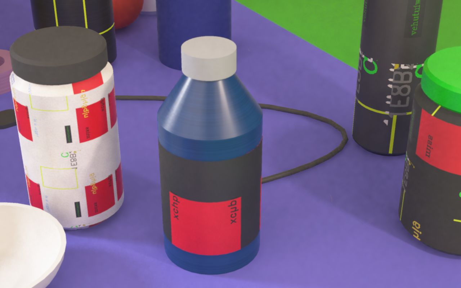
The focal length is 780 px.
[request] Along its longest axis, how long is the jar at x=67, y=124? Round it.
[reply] That's around 13 cm.
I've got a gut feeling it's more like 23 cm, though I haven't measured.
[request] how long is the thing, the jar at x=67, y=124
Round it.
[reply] Maybe 13 cm.
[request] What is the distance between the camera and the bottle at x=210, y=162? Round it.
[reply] It's about 42 cm away.
